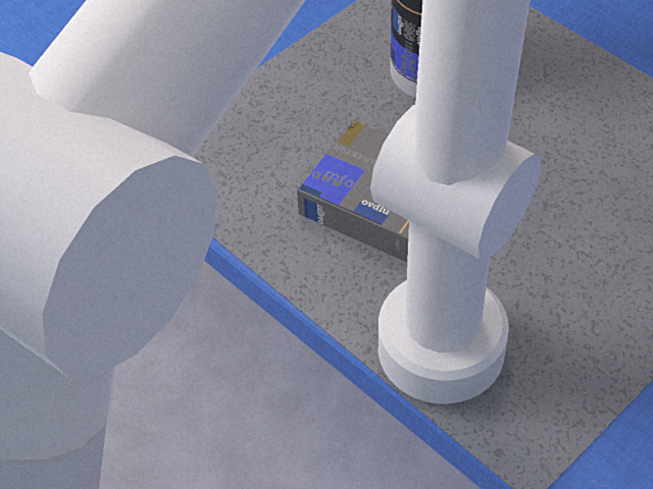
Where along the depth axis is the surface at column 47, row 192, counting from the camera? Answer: 25 cm
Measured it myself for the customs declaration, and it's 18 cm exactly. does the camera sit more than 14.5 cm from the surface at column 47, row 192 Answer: yes
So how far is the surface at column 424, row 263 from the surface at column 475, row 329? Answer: 5.5 cm
